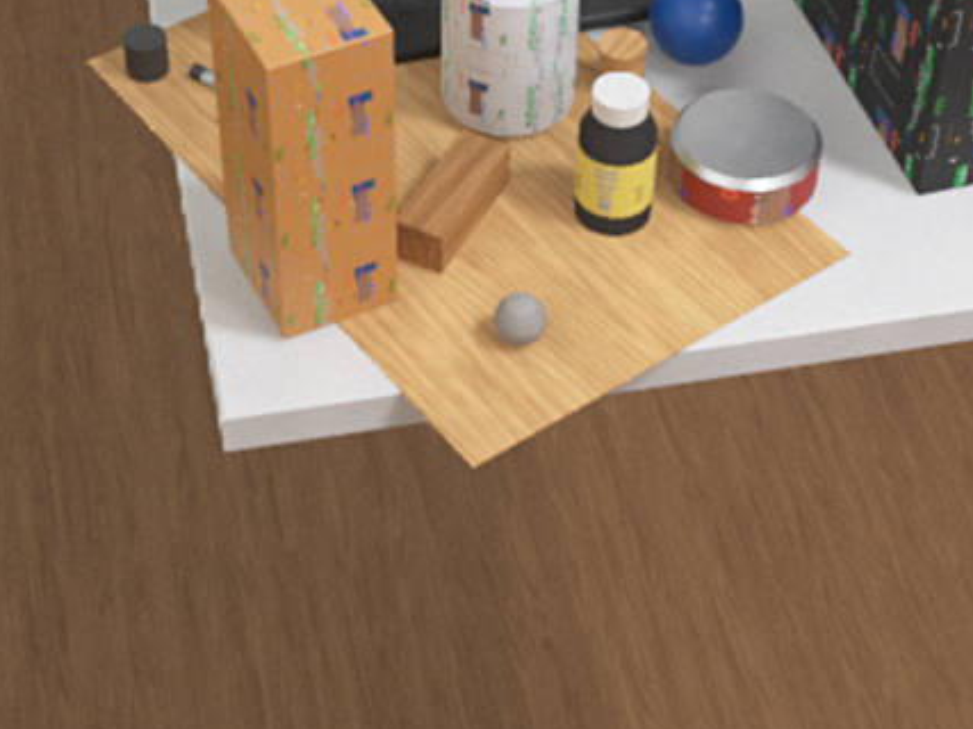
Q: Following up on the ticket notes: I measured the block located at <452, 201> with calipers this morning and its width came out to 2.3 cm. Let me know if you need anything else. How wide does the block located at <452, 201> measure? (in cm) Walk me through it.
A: True size = 2.3 cm (your figure)
No estimate is needed, so the answer is 2.3 cm.
